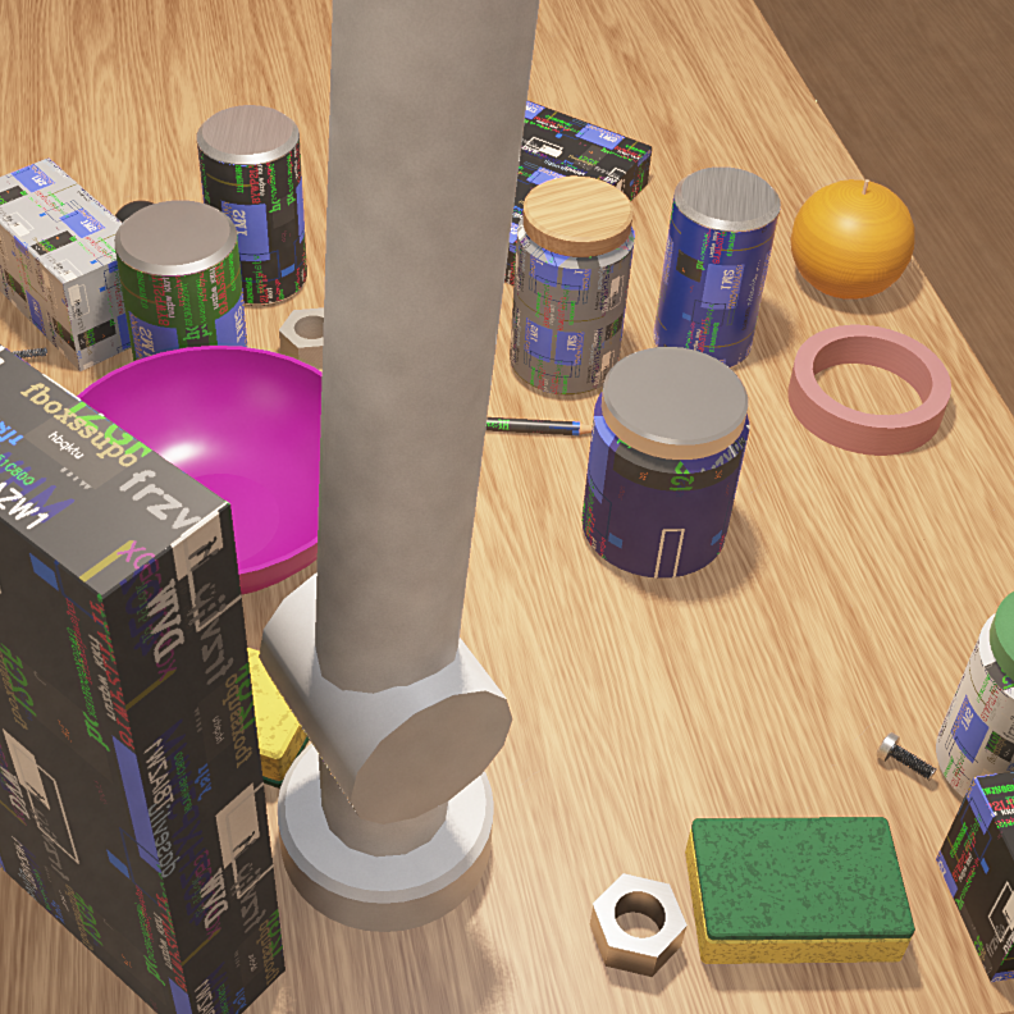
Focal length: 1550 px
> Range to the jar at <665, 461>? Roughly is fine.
~83cm.
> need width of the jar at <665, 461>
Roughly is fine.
~8cm.
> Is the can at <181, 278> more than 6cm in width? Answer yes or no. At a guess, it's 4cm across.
Yes.
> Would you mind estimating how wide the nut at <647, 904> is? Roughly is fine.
~4cm.
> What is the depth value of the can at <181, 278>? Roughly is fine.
~92cm.
